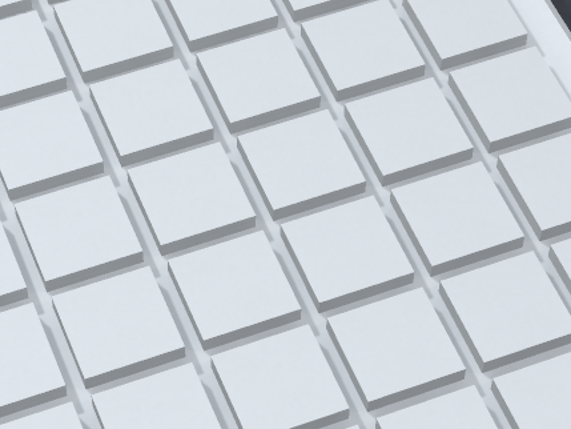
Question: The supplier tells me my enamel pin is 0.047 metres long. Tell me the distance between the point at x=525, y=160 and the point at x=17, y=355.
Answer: approx. 0.088 metres

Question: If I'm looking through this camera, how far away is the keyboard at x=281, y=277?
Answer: approx. 0.315 metres

